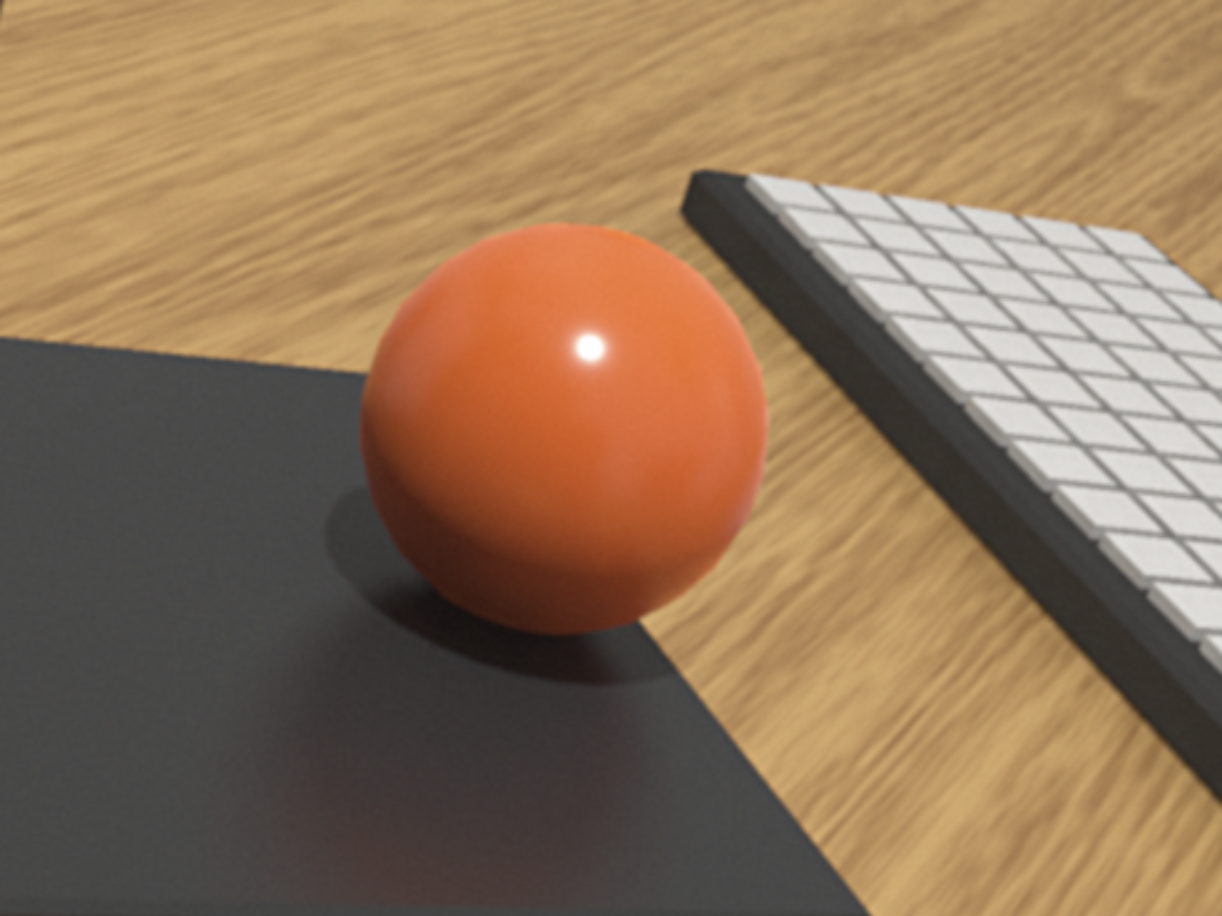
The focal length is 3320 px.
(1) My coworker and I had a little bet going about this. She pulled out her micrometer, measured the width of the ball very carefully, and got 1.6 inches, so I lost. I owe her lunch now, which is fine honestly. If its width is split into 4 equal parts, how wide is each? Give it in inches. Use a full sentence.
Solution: That would be 0.4 inches.
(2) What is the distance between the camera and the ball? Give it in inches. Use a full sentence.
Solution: The range from the camera to the ball is 12.5 inches.
